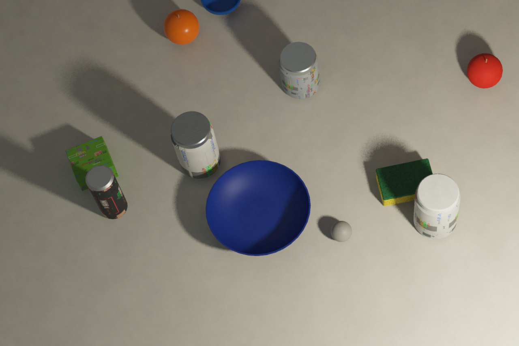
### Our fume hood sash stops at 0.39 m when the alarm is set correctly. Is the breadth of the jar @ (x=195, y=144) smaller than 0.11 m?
Yes.

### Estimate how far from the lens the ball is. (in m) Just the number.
2.05

